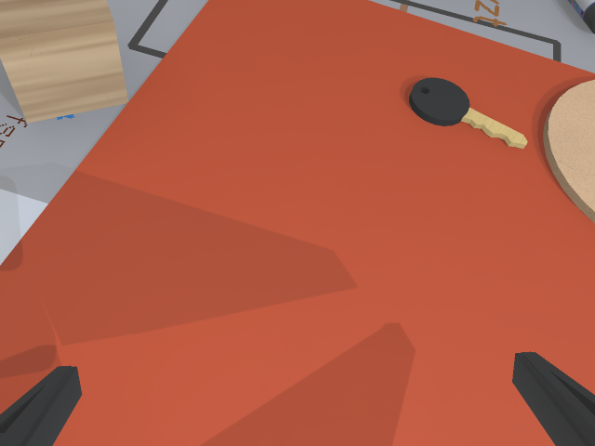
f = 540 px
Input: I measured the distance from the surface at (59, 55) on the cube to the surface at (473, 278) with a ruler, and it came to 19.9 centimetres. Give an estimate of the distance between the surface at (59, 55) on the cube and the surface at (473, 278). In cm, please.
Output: 19.9
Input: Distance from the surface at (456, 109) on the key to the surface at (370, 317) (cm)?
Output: 12.7
